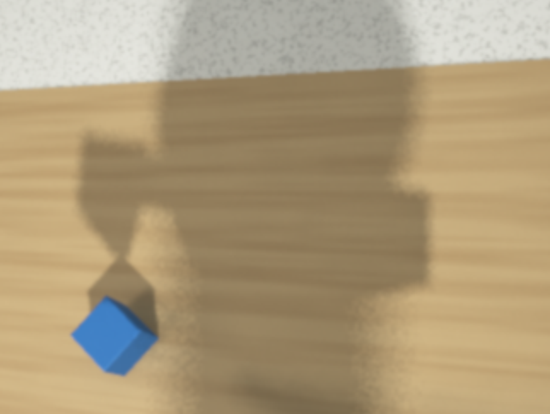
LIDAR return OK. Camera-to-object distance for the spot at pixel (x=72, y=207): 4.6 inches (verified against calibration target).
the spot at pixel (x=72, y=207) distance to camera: 4.6 inches
